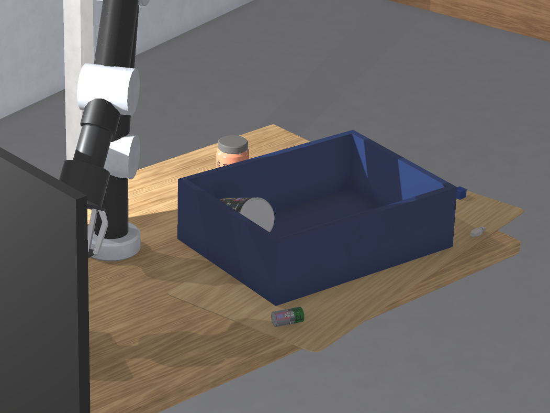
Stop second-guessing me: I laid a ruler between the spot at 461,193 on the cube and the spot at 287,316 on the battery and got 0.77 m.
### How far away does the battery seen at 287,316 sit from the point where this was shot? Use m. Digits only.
4.13

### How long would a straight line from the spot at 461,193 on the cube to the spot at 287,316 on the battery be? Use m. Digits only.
0.77

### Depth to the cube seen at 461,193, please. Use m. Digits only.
4.71

